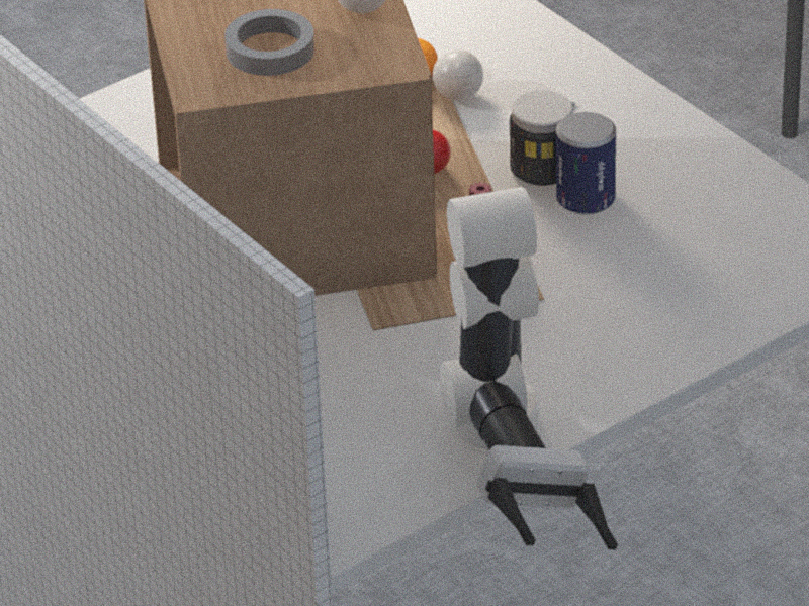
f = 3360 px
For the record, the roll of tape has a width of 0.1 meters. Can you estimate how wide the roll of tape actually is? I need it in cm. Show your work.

Physical size = 10.0 cm (given)
Answer: 10.0 cm
